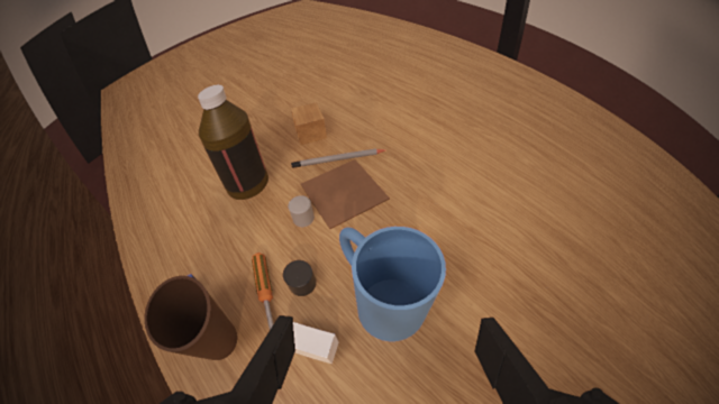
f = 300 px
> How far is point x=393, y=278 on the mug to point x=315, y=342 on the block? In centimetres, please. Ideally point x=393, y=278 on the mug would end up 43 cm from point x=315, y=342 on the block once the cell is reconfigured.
The distance is about 10.6 cm.
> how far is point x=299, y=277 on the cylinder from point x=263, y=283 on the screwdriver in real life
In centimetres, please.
They're about 4.1 cm apart.
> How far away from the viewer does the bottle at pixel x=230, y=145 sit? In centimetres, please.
Around 31.6 cm.
